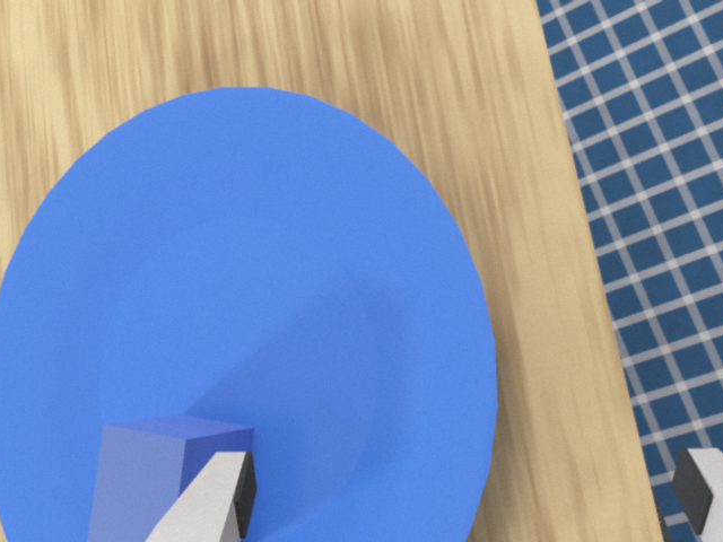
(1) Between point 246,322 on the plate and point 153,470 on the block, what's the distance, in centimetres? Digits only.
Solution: 7.5
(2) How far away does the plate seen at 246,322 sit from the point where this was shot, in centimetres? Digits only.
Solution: 29.6
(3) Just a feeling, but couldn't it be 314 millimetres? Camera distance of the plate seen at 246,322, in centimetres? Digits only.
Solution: 29.6
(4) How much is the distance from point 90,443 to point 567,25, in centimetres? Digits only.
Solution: 88
